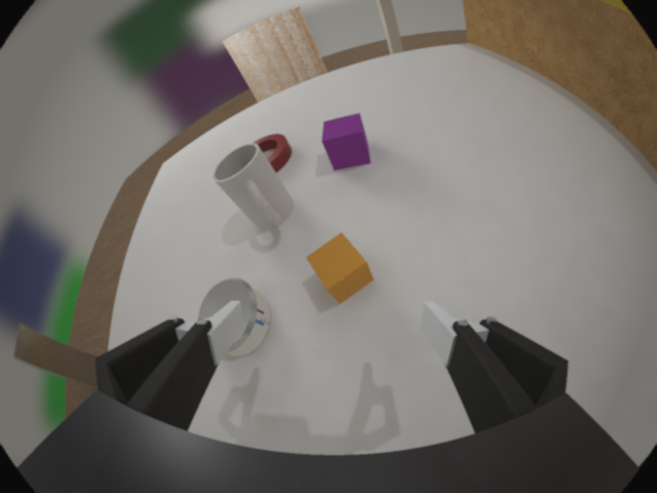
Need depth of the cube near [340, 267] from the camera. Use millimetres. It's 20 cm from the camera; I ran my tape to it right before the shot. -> 200 millimetres
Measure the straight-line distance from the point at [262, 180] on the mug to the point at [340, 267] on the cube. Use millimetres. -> 135 millimetres
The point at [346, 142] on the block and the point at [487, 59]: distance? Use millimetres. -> 601 millimetres
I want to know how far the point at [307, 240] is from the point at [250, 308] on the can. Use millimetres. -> 104 millimetres
